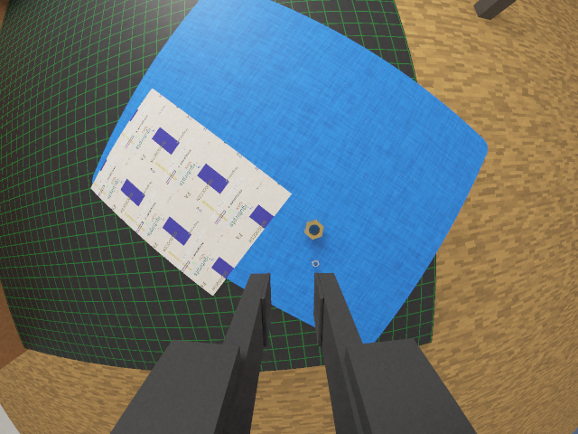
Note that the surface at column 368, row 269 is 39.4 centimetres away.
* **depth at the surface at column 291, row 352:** 41.2 centimetres
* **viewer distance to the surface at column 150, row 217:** 38.4 centimetres
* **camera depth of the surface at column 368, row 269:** 39.4 centimetres
